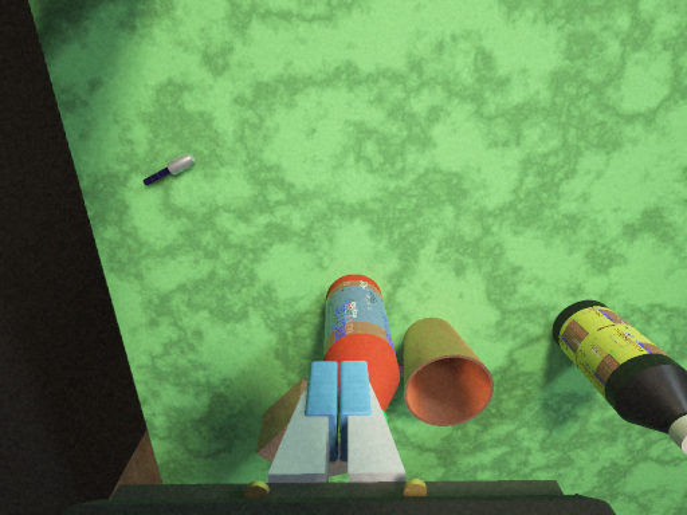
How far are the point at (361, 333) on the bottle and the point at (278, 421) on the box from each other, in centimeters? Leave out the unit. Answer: 19.4
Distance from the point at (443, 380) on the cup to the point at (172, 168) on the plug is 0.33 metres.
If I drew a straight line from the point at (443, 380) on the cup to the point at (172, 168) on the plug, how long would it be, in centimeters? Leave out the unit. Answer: 33
